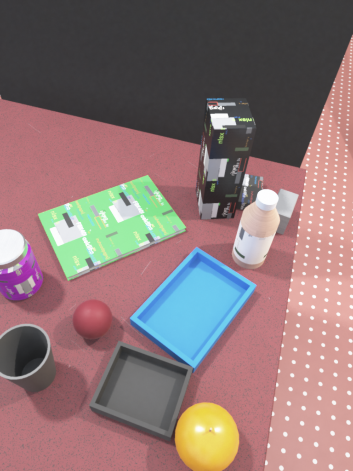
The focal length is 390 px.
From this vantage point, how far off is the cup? roughly 534 mm
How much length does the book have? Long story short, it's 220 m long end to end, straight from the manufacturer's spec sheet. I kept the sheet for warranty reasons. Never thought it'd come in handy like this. It looks closer to 221 mm, so I'd double-check that 220 m.
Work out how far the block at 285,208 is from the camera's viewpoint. roughly 679 mm
